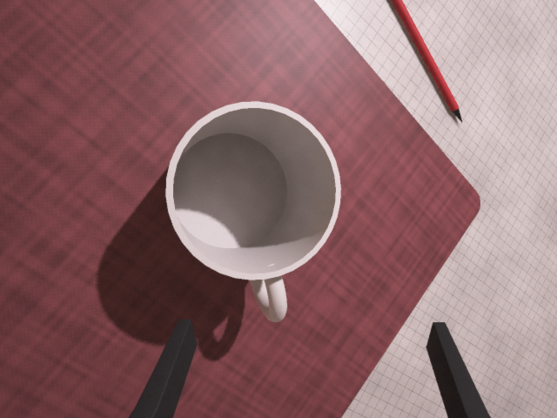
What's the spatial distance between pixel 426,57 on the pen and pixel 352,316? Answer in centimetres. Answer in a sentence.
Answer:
It comes to 22.7 cm.
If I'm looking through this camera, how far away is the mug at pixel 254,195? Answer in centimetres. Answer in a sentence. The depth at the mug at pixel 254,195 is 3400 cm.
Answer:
Roughly 26 cm. The 3400 cm figure must have the wrong number or unit.
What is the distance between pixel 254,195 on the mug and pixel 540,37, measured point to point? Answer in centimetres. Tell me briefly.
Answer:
approx 33.4 cm
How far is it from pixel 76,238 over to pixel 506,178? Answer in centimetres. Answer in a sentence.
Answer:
I'd say 36.8 cm.
